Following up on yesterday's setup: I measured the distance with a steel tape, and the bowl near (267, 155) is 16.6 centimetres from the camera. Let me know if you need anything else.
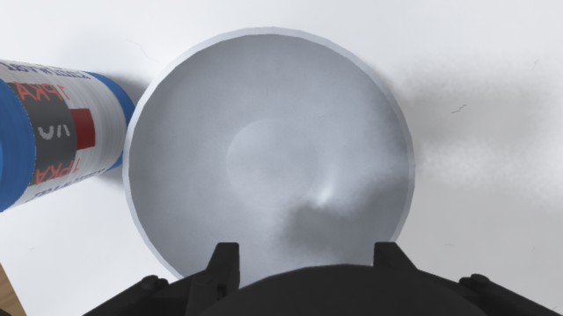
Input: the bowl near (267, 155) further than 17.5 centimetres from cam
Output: nope
